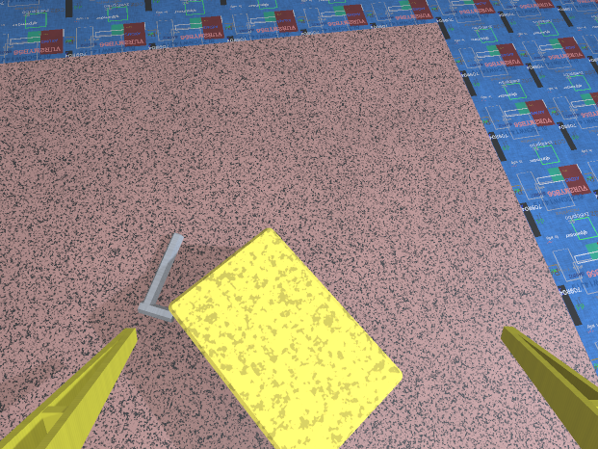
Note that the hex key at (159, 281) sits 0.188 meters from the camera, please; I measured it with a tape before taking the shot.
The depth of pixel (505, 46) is 1.185 meters.
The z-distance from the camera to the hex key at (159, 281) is 0.188 meters.
